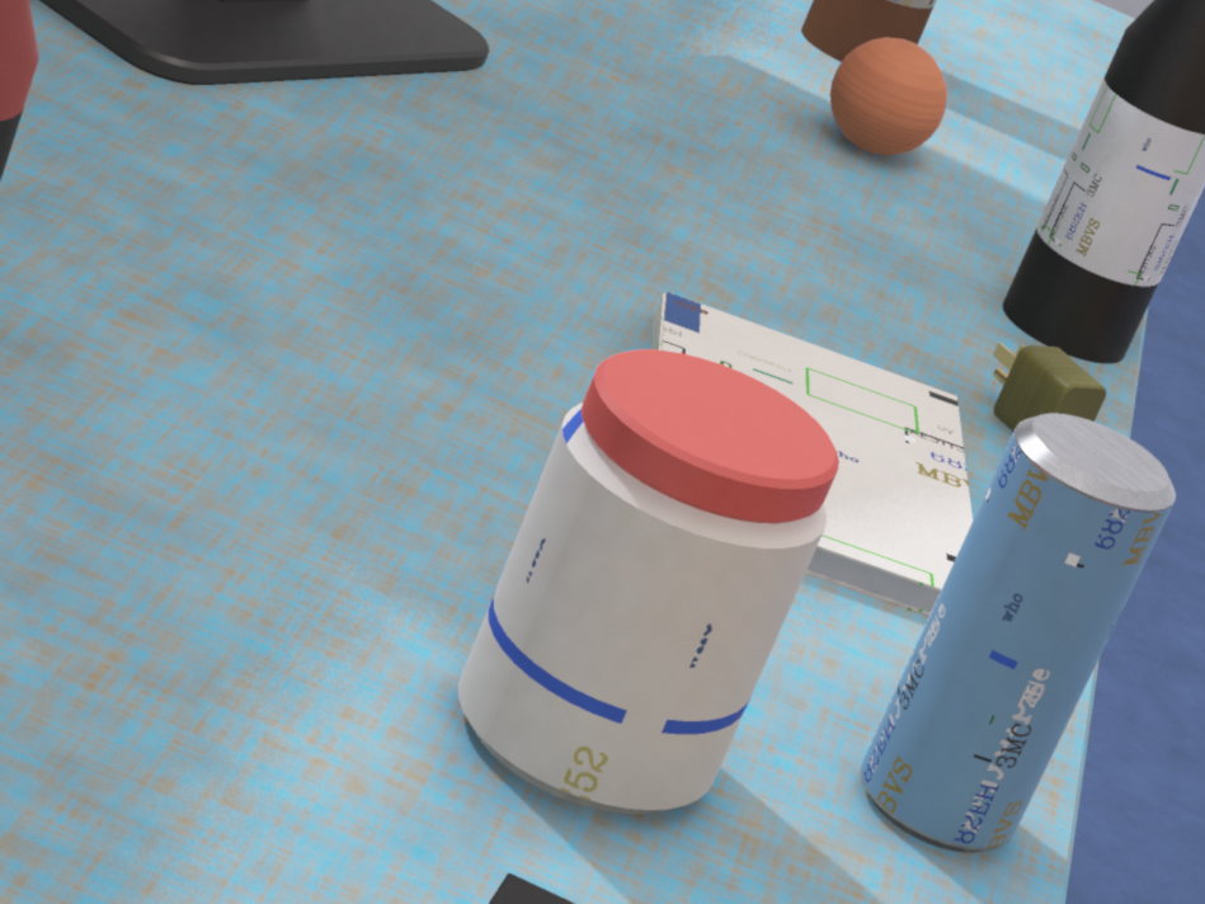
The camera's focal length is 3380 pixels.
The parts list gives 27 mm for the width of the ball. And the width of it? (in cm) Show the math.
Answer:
Physical size = 2.7 cm, as given
Answer: 2.7 cm
